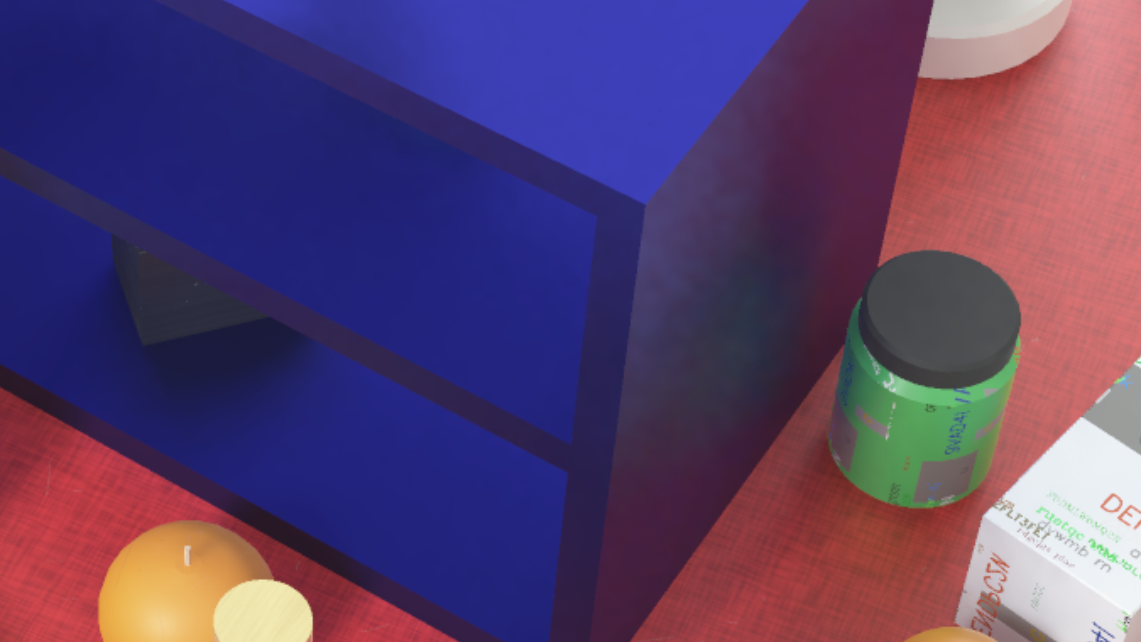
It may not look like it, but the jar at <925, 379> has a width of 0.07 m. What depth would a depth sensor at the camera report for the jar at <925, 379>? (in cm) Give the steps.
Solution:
Real size ≈ 7.0 cm, as given
Edge pixels: (842, 358), (1008, 399)
Size in the image = √((1008 − 842)² + (399 − 358)²) = 171 px
Focal length ≈ 3390 px
Distance from the camera = focal length × real size / size in the image = 3390 × 7.0 / 171 = 138.8 cm
